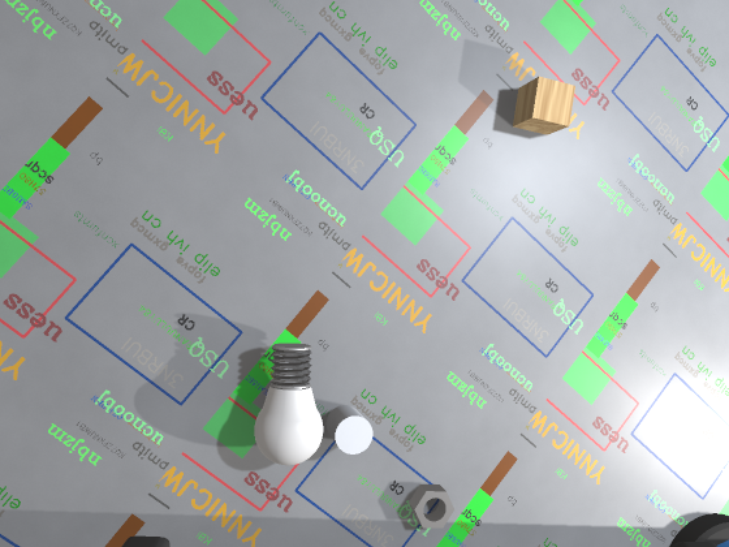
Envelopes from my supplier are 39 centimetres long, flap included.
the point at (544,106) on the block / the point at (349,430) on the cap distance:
25 centimetres
